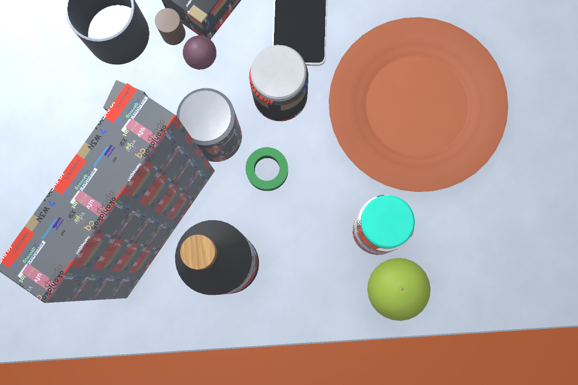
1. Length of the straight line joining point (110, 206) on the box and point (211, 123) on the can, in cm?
23 cm.
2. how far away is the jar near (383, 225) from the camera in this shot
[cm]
84 cm.
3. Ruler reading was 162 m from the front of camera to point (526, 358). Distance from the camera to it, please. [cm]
162 m can't be right. It looks like about 162 cm.
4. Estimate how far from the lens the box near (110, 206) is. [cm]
65 cm.
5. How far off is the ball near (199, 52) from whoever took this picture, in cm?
94 cm.
